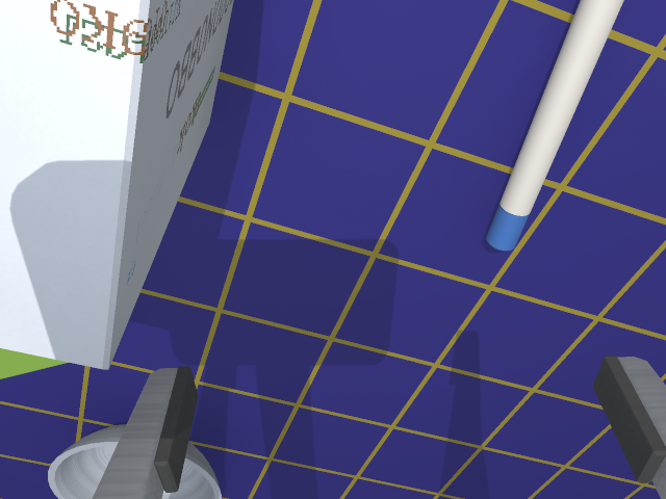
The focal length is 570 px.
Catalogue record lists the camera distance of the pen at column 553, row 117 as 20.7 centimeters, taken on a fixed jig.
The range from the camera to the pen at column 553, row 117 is 20.7 centimeters.
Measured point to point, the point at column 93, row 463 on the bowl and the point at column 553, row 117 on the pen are 32.7 centimeters apart.
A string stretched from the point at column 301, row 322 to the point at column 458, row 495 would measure 19.3 centimeters.
